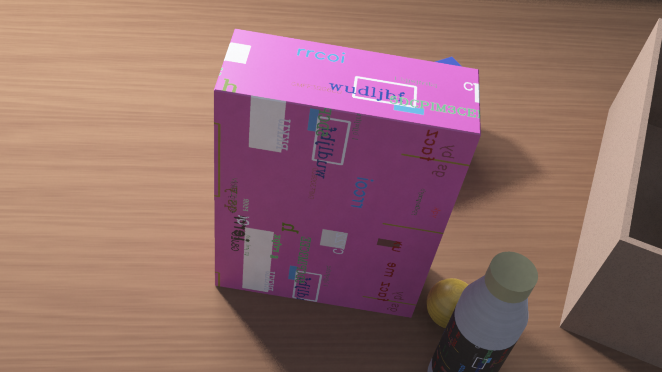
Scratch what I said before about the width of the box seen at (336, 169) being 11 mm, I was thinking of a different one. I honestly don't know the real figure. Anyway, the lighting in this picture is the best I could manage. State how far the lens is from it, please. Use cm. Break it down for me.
Physical size: about 15.9 cm
Edge pixels: (214, 155), (457, 195)
Size in pixels = sqrt((457 - 214)^2 + (195 - 155)^2) = 246 px
Focal length: about 730 px
Depth = focal length * physical size / size in pixels = 730 * 15.9 / 246 = 47.2 cm
